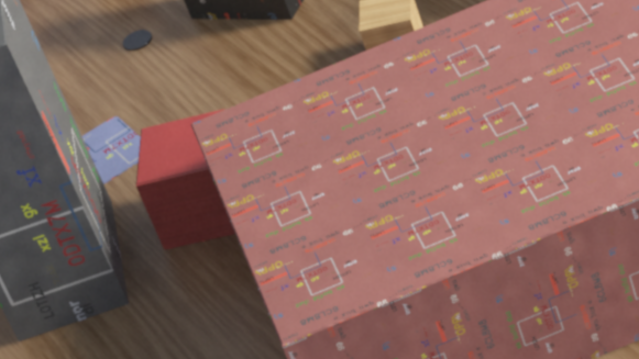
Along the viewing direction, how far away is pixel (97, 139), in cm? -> 139.5
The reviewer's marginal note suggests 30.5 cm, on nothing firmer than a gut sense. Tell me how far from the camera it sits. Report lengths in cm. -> 139.5
